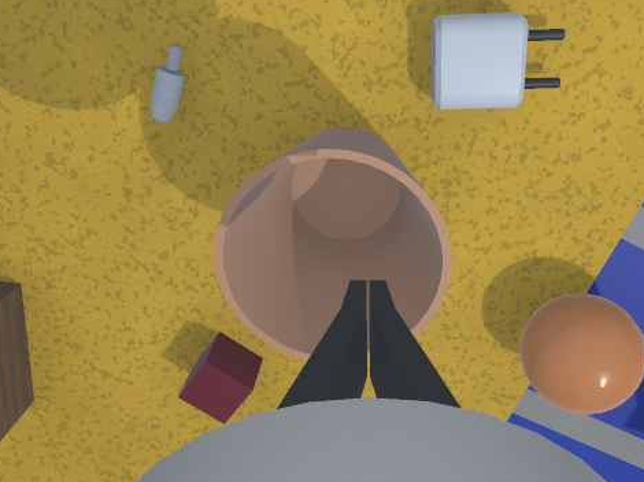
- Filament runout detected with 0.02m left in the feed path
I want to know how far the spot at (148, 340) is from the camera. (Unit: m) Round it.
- 0.33m
